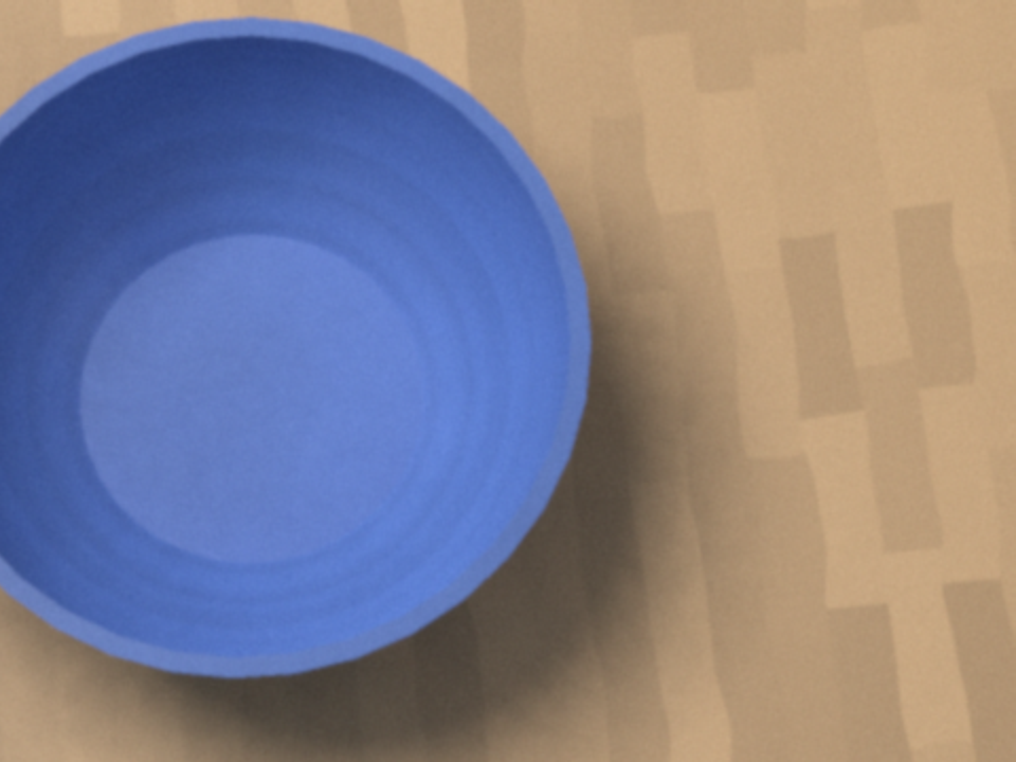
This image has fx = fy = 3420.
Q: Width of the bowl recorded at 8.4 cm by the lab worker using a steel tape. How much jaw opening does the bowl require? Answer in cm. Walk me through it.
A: Real size ~ 8.4 cm, as given
Answer: 8.4 cm
